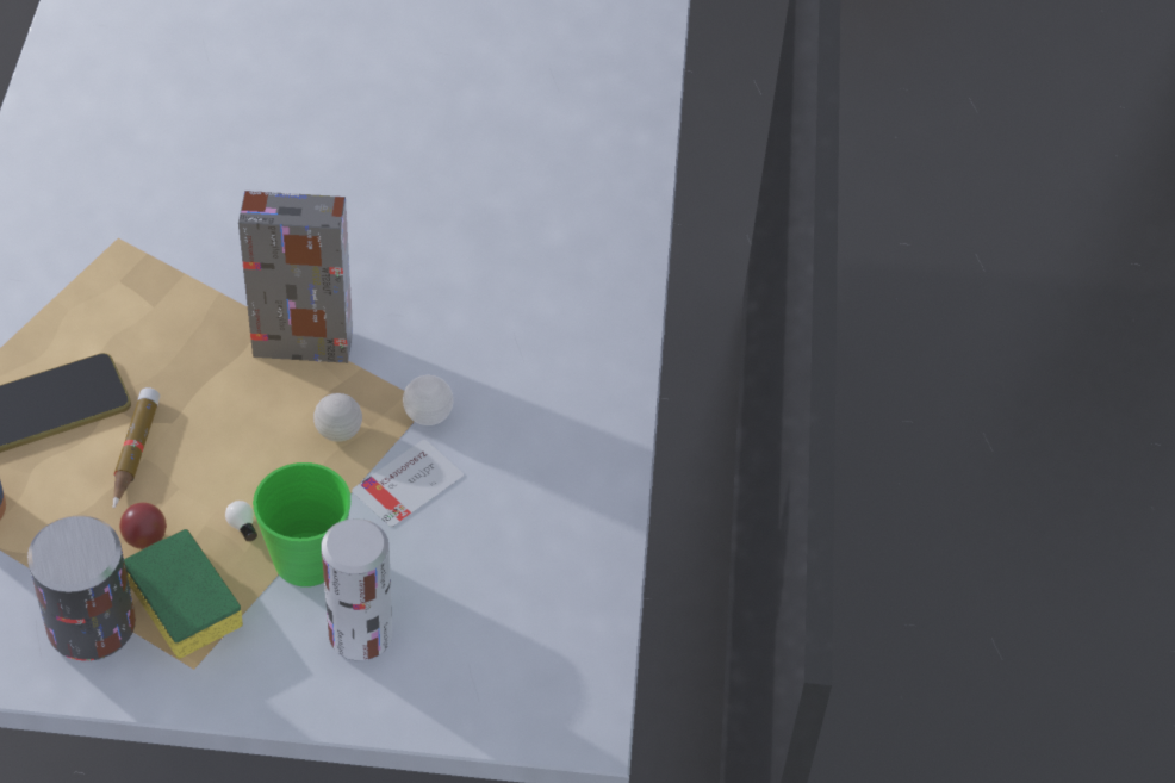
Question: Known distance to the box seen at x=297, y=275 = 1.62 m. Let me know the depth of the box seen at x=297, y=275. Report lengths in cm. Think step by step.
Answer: Distance from the camera ≈ 162.0 cm (from the question)
So the depth is 162.0 cm.
